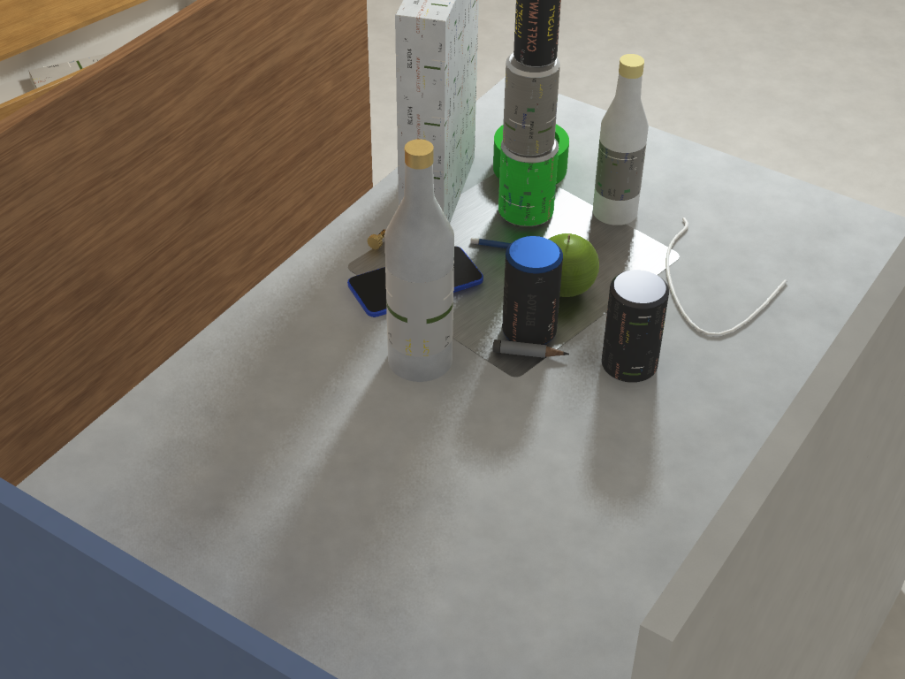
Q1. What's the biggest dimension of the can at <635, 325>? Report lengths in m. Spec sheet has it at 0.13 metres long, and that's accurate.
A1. 0.13 metres

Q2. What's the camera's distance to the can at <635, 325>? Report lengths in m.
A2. 1.53 metres

